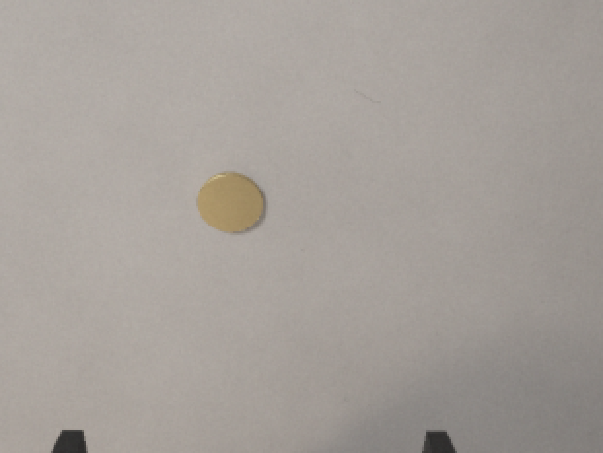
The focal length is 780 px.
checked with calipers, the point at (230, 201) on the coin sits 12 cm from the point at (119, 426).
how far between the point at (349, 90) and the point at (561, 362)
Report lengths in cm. 15 cm
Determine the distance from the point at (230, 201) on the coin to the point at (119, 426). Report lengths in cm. 12 cm
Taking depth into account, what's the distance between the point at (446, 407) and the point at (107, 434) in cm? 15 cm
